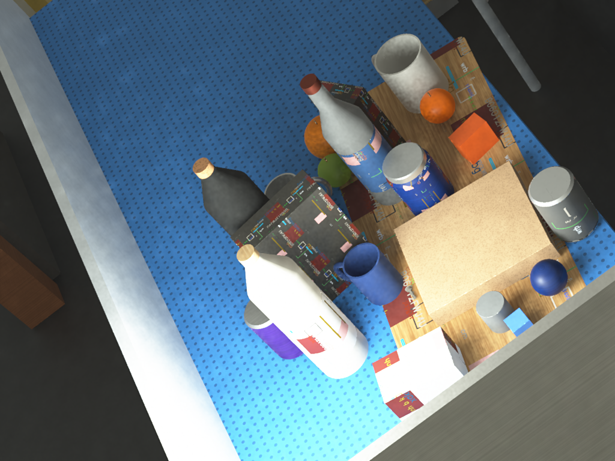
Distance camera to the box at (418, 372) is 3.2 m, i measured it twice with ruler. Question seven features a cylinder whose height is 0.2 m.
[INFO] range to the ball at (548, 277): 3.2 m.
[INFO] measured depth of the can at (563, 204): 3.2 m.
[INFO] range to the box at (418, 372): 3.2 m.
